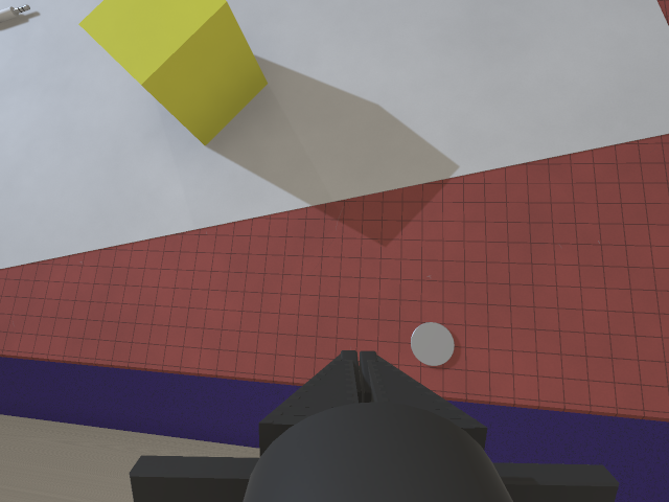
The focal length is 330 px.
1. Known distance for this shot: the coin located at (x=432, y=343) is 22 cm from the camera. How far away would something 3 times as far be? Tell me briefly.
That comes to 66 cm.
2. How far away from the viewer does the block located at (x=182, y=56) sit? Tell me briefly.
It's 21.2 cm away.
